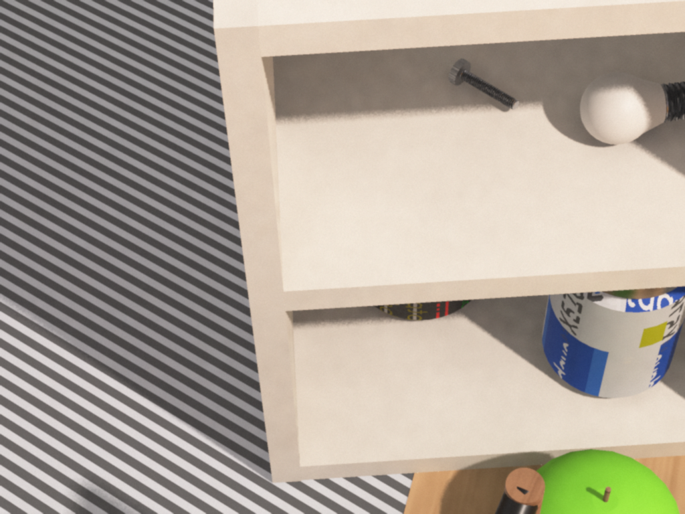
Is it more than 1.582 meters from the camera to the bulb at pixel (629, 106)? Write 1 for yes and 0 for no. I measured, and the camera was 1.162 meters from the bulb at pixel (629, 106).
0
